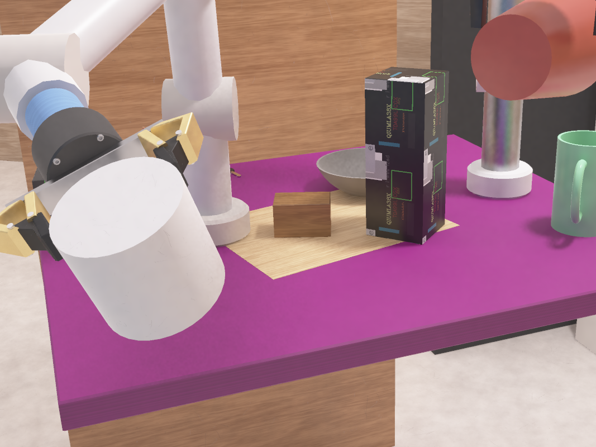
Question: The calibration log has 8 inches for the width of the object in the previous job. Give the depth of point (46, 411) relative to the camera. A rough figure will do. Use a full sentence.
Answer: Point (46, 411) has a depth from the camera of 85 inches.

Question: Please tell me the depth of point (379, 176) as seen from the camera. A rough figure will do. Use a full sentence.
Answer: Relative to the camera, point (379, 176) sits at a depth of 38 inches.

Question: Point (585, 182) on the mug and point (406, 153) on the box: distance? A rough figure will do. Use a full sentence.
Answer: Point (585, 182) on the mug and point (406, 153) on the box are 8 inches apart.

